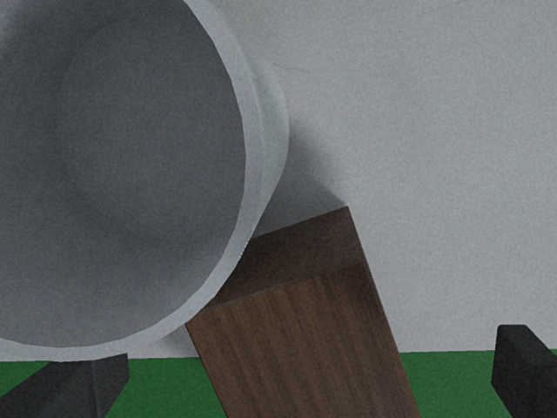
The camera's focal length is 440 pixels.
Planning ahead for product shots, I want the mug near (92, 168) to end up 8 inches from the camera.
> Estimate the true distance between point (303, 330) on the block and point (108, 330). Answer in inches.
1.7 inches.
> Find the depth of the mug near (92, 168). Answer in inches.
6.1 inches.
